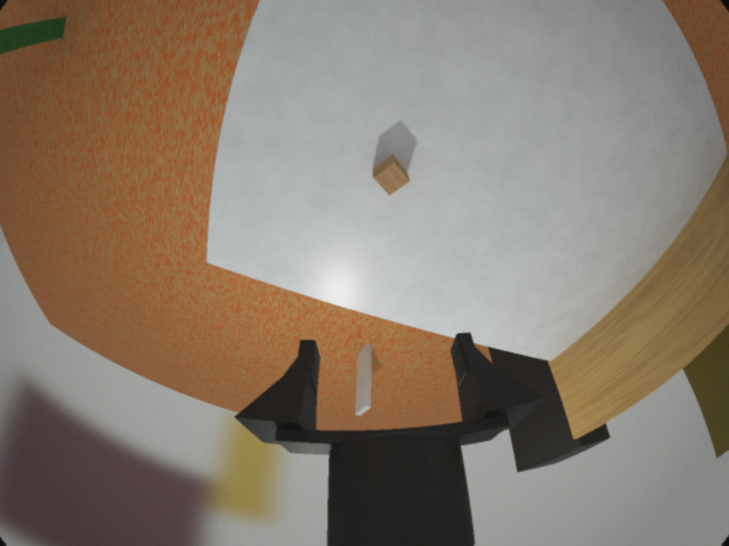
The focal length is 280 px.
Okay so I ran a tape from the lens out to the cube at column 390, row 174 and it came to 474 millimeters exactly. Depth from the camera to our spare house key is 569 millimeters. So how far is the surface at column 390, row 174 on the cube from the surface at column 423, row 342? 2597 millimeters
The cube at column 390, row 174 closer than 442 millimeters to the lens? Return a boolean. False
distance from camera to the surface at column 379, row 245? 637 millimeters
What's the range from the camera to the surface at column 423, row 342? 2837 millimeters
